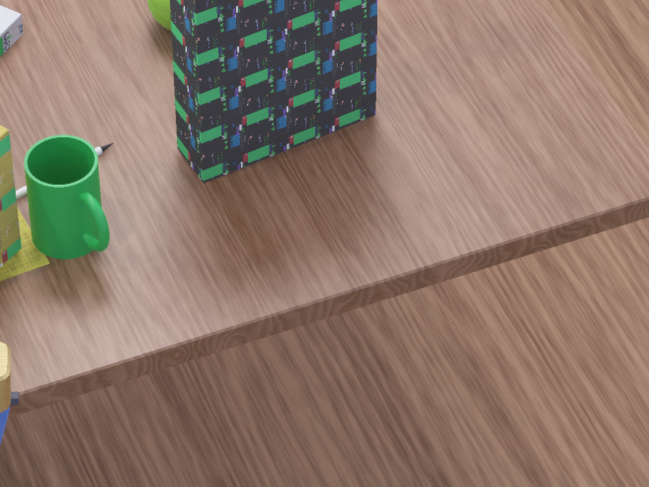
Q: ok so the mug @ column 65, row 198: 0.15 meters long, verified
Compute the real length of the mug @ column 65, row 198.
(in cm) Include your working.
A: True size ≈ 15.0 cm (given)
So the length is 15.0 cm.
